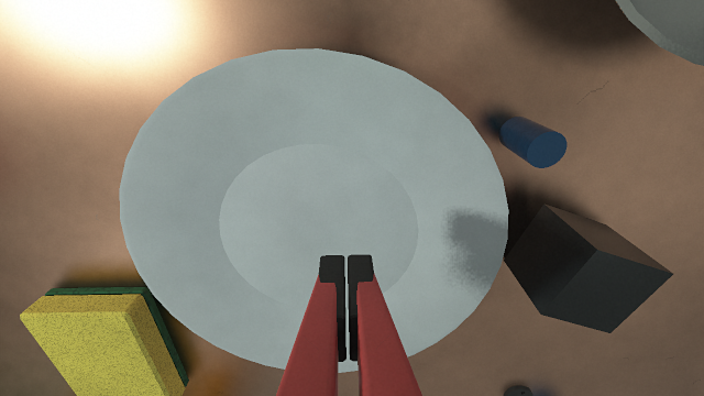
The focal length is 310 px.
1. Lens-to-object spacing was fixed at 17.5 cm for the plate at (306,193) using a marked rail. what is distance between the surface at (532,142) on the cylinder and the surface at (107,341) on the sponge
~27.9 cm
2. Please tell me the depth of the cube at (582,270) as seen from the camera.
~14.8 cm
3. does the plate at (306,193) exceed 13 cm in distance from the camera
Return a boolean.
True
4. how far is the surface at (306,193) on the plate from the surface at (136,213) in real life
~9.1 cm
